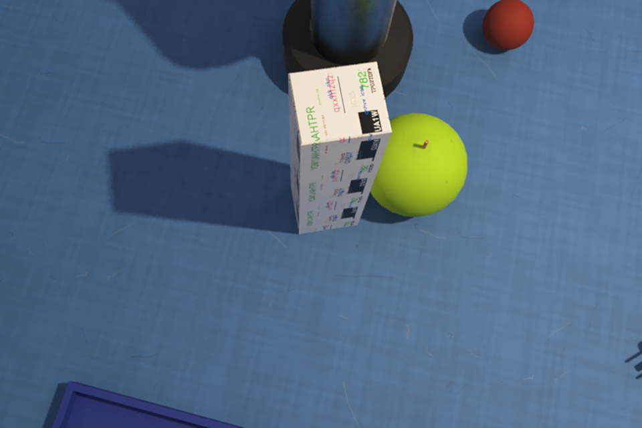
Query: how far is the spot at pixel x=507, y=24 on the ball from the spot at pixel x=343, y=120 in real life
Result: It comes to 9.7 inches.
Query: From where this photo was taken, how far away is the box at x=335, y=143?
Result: The box at x=335, y=143 sits about 12 inches away.
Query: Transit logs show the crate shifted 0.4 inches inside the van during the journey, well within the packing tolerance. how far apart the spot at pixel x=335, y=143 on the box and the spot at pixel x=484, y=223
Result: It comes to 8.3 inches.
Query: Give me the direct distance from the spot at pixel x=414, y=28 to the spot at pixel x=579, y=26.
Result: The distance is about 5.5 inches.
